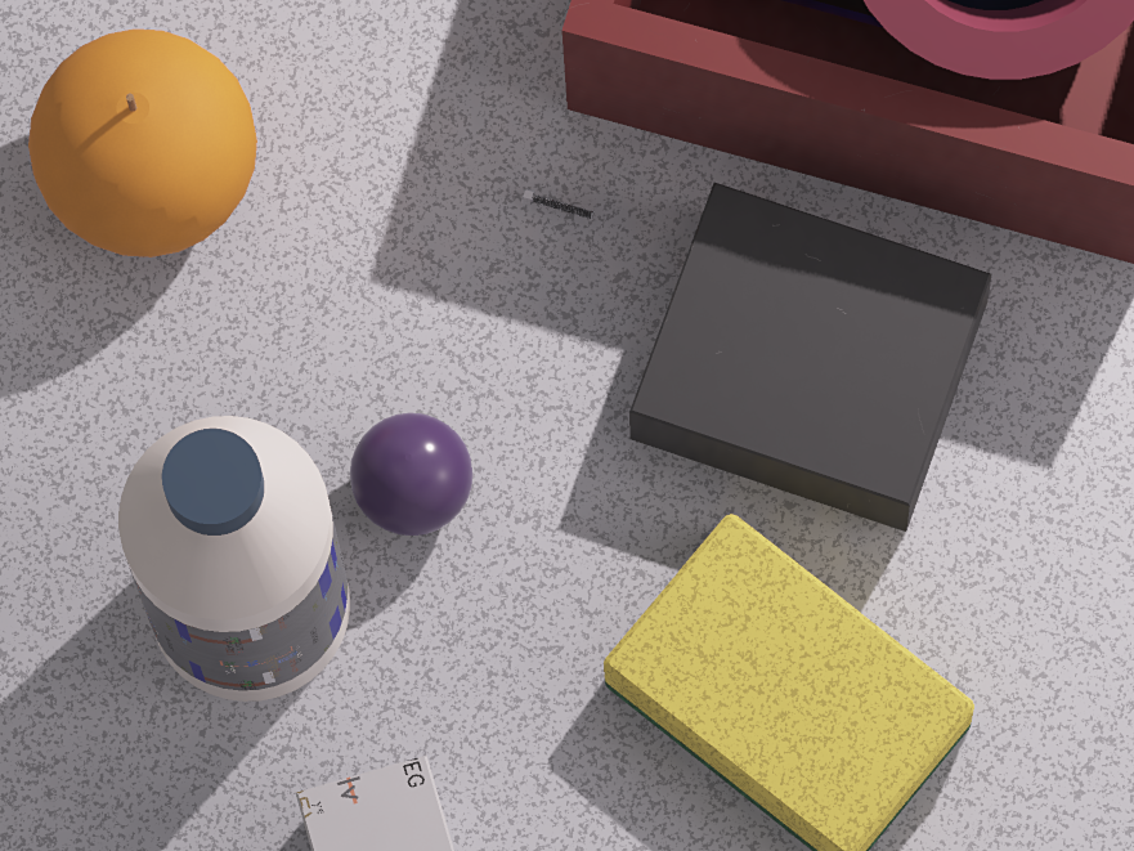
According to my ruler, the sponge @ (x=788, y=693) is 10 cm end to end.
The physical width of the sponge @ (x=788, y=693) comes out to 7 cm.
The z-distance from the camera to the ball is 177 cm.
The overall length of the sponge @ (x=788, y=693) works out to 10 cm.
